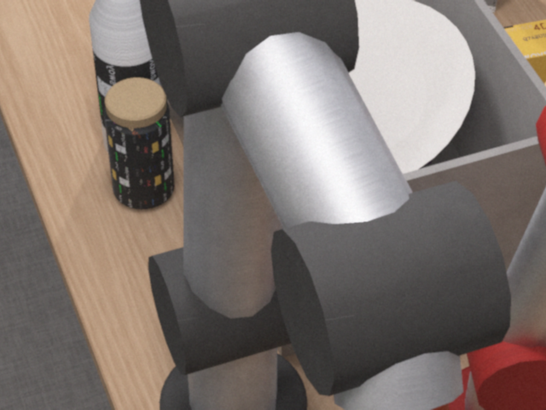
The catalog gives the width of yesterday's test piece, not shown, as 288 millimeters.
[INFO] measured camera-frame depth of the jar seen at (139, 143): 1489 millimeters
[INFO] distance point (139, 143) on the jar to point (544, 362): 498 millimeters
